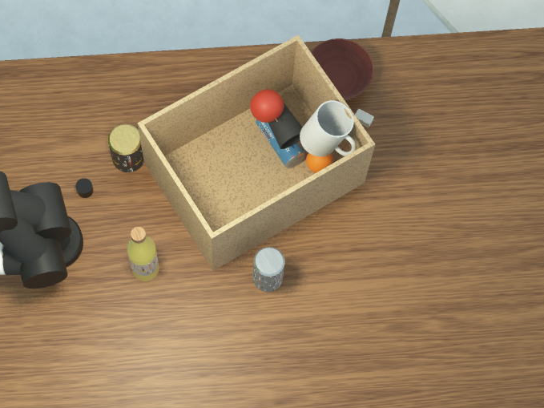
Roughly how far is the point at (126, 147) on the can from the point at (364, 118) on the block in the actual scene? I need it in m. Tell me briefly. They're about 0.55 metres apart.
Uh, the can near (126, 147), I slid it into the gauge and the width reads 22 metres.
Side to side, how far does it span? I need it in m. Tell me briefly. Roughly 0.07 metres. The 22 metres figure must have the wrong number or unit.
